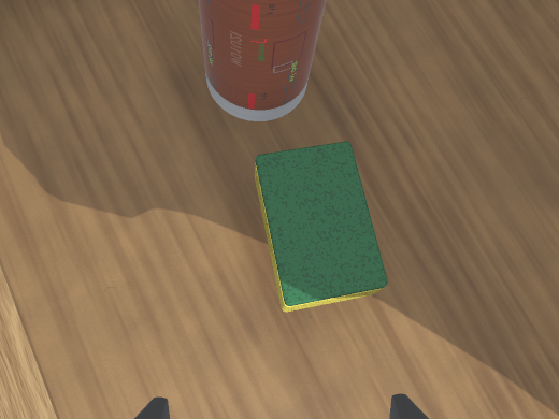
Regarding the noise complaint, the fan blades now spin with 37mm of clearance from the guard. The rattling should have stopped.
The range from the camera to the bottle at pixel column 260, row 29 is 255mm.
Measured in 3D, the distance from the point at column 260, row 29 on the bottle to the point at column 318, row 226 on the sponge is 107mm.
